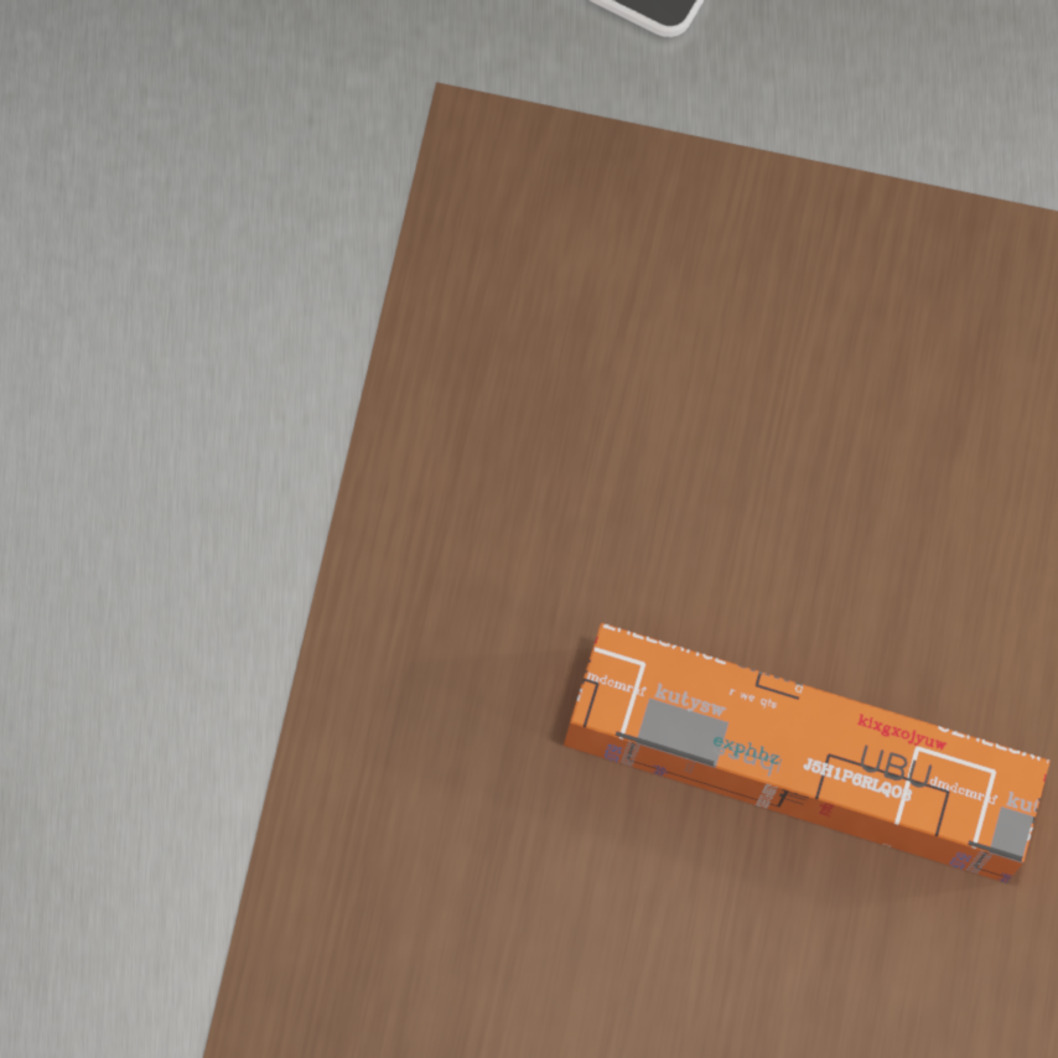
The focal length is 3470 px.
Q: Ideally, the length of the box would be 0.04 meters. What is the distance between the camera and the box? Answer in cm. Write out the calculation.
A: Actual size ≈ 19.7 cm
Endpoints: (583, 685), (1033, 823)
Size in the image = √((1033 - 583)² + (823 - 685)²) = 471 px
Distance = focal length · actual size / size in the image = 3470 · 19.7 / 471 = 145.1 cm
